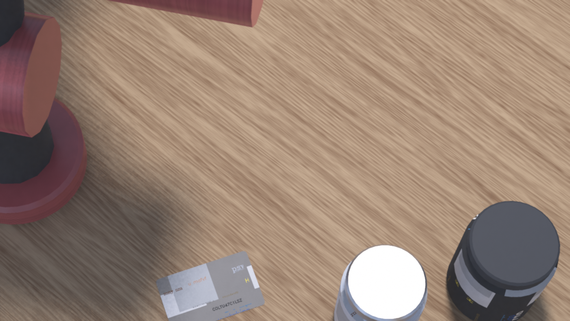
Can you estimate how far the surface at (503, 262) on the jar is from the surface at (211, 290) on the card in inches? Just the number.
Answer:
10.3
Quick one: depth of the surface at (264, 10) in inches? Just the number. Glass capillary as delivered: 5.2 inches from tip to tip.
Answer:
45.9
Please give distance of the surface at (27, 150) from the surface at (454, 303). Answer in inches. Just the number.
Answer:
15.6
